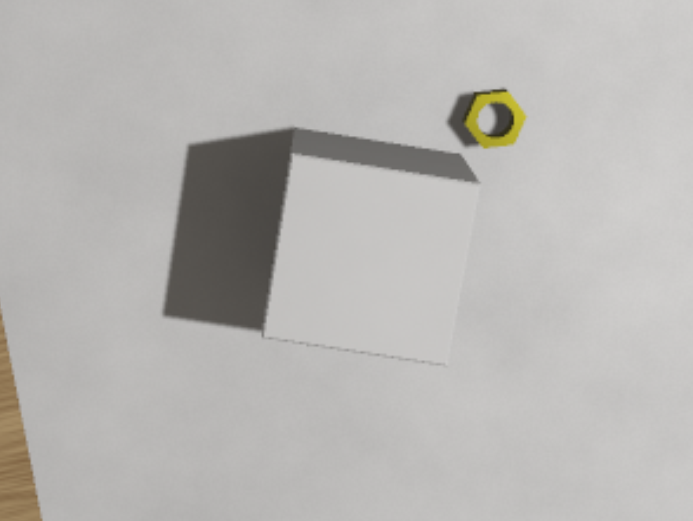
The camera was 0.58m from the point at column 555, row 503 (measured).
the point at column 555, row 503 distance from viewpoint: 0.58m.
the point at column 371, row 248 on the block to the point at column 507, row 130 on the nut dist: 0.091m.
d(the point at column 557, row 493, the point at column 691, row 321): 0.093m.
